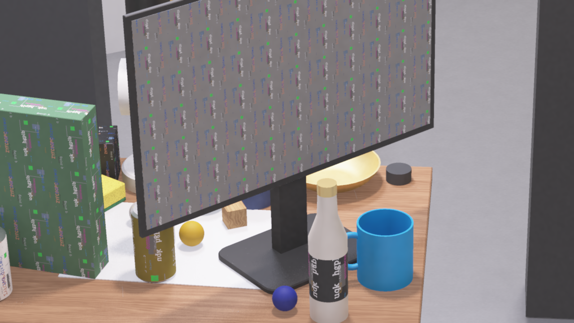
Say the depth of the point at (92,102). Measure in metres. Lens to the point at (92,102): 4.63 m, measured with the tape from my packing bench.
4.63 m
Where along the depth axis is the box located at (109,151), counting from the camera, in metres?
3.01 m
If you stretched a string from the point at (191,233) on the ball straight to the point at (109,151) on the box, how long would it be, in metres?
0.28 m
